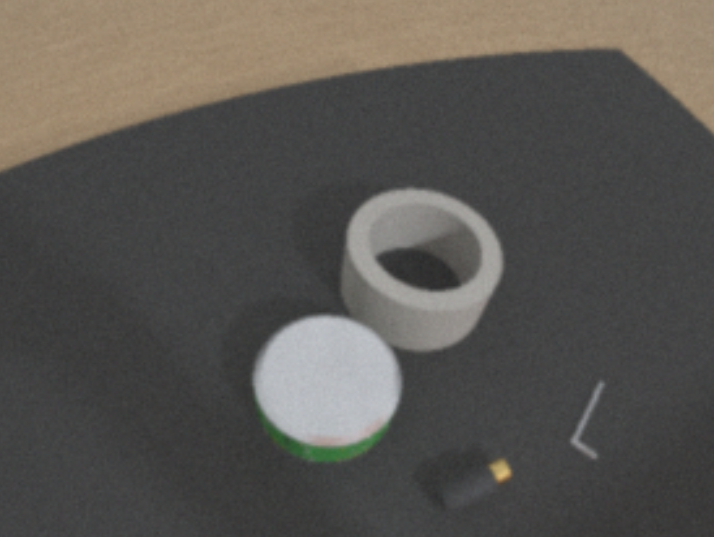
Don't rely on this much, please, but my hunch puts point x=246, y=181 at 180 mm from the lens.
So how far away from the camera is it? Approx. 453 mm
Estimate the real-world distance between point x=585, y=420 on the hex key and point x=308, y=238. Approx. 238 mm
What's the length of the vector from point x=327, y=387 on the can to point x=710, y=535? Approx. 290 mm
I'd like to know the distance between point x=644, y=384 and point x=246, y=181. Approx. 350 mm
